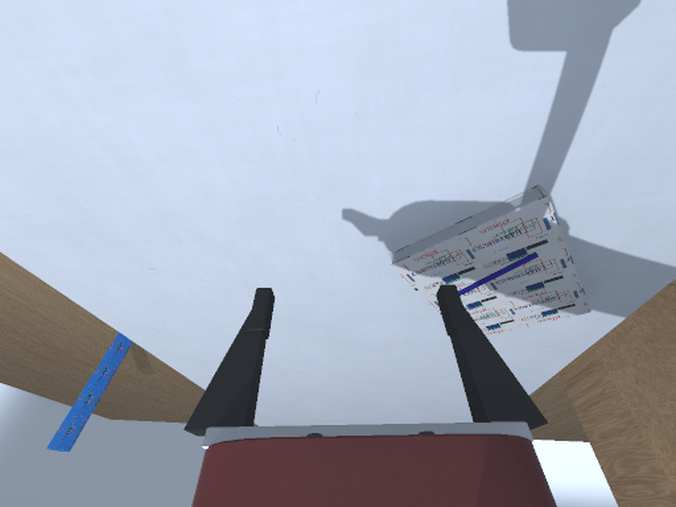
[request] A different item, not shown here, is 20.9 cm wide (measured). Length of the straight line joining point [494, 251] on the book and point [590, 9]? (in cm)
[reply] 14.3 cm
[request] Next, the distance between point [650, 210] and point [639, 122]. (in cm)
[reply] 8 cm
